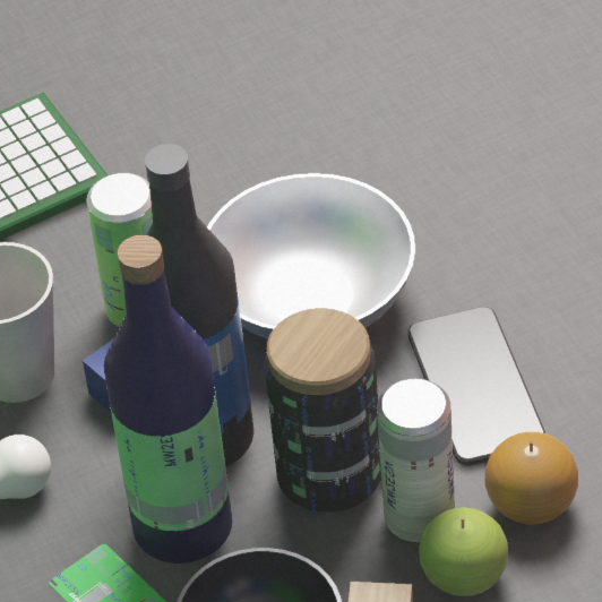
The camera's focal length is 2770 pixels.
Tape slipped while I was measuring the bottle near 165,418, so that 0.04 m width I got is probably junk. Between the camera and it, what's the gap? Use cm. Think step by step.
Physical size ≈ 7.5 cm
Edge pixels: (110, 406), (214, 391)
Size in pixels = √((214 - 110)² + (406 - 391)²) = 105 px
Depth = focal length × physical size / size in pixels = 2770 × 7.5 / 105 = 197.9 cm
